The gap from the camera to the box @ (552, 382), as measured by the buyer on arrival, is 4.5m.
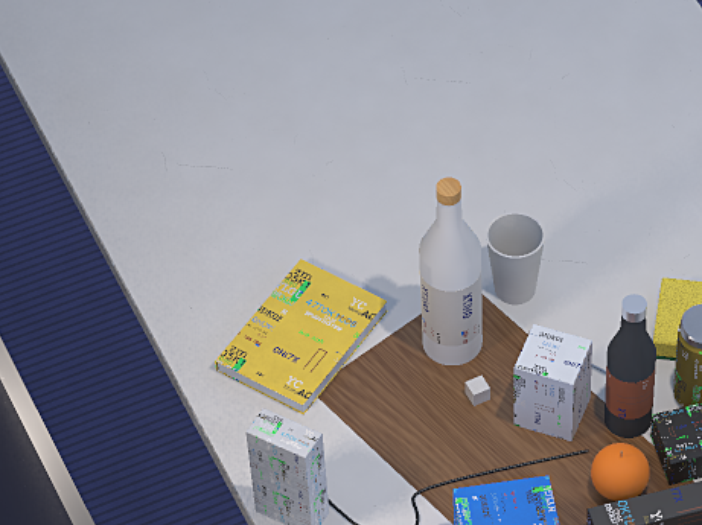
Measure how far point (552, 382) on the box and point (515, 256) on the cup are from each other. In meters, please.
0.25
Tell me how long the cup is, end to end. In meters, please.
0.15
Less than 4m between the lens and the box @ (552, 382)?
nope
